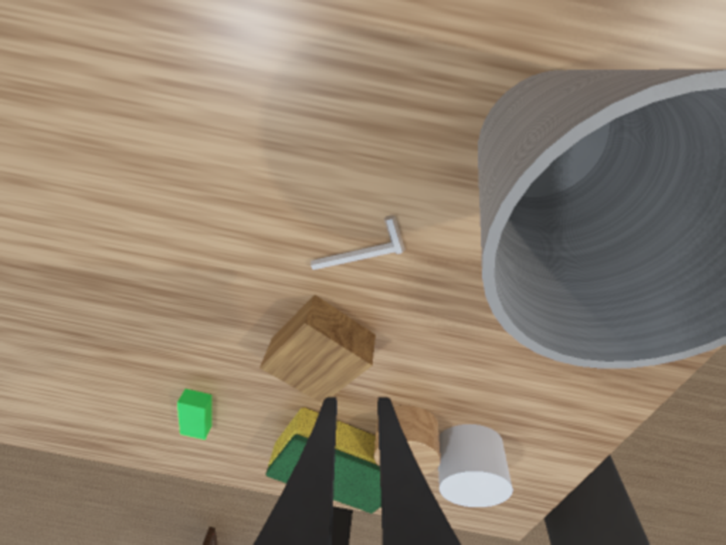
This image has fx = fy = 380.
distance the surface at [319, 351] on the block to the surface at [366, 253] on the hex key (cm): 6.5
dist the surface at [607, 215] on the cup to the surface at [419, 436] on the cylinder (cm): 18.7
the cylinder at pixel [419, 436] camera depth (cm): 26.5
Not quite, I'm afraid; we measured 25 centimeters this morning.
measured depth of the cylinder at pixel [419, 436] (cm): 25
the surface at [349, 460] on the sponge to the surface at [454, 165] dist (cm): 21.1
